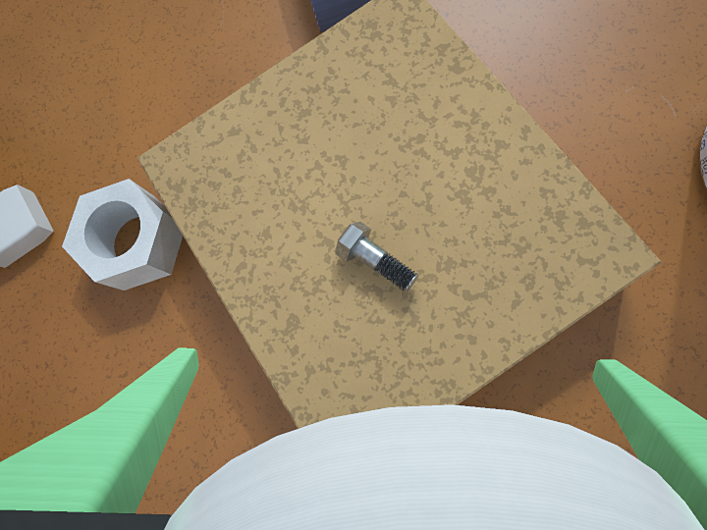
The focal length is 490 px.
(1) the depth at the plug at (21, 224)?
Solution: About 21.4 centimetres from the camera.
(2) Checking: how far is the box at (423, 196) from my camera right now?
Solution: Looks like 17.5 centimetres.
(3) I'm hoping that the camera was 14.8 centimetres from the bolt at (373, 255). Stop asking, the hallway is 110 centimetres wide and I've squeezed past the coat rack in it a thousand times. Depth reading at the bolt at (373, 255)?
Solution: Estimated at 16.2 centimetres.
